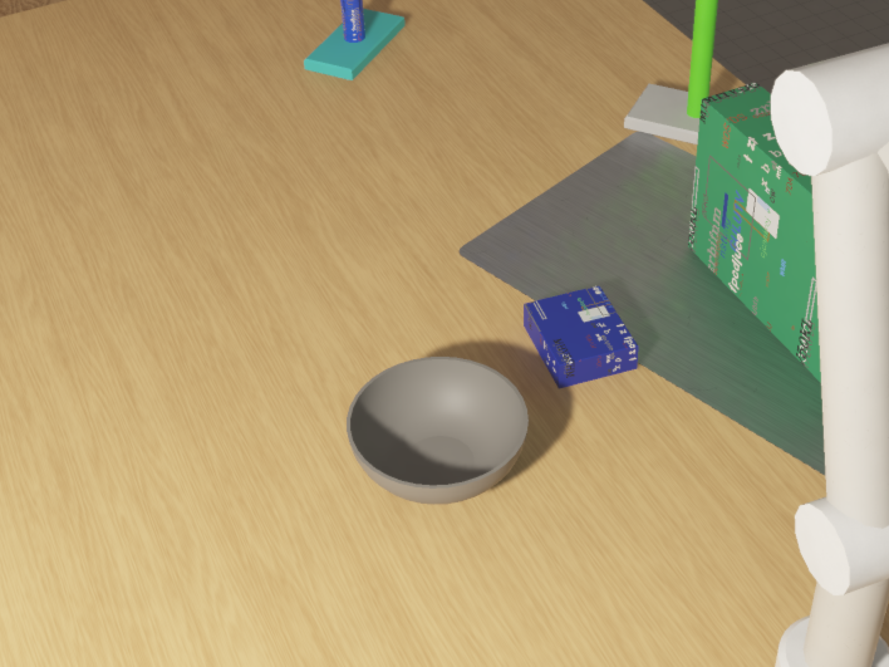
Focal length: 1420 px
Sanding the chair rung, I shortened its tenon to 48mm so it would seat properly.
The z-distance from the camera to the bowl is 1144mm.
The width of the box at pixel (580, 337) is 76mm.
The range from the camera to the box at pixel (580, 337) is 1182mm.
